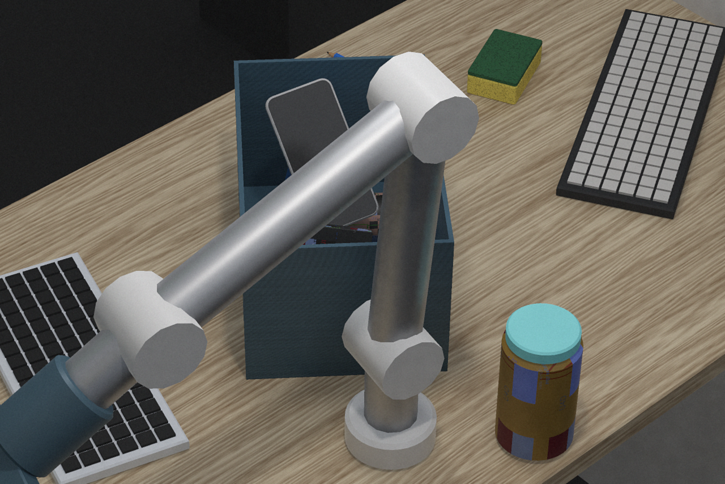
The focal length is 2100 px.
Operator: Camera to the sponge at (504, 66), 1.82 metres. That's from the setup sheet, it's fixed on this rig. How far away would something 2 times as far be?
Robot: 3.64 metres
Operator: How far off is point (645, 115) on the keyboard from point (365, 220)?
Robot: 0.29 metres
